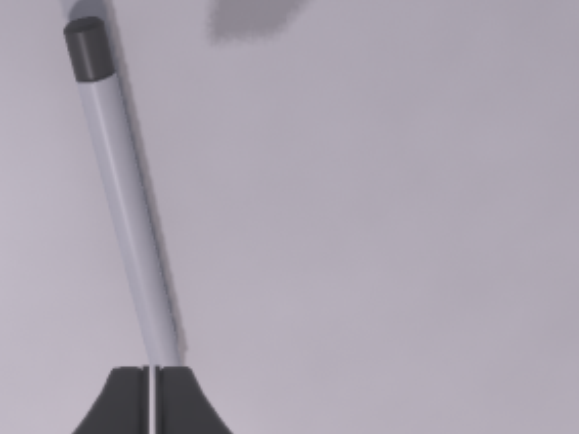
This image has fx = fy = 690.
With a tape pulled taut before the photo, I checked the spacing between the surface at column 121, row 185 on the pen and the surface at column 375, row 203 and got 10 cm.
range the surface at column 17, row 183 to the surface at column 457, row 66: 16 cm
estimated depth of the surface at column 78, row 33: 19 cm
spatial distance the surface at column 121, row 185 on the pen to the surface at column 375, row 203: 10 cm
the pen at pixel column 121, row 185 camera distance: 22 cm
